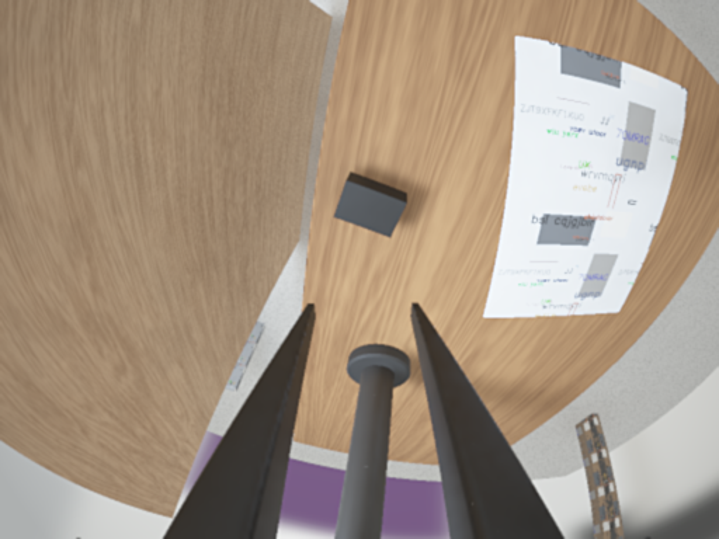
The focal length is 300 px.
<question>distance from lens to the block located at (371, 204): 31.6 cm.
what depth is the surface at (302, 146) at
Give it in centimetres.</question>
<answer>Roughly 130.8 cm.</answer>
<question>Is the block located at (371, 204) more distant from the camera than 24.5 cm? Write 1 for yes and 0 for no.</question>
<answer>1</answer>
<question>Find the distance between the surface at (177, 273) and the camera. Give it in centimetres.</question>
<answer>Roughly 56.9 cm.</answer>
